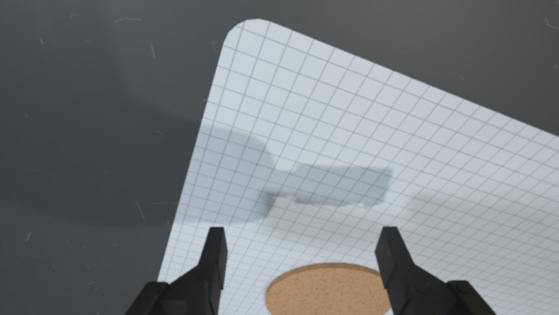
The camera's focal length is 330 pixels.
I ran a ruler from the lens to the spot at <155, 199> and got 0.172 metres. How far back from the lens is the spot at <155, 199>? 0.172 metres
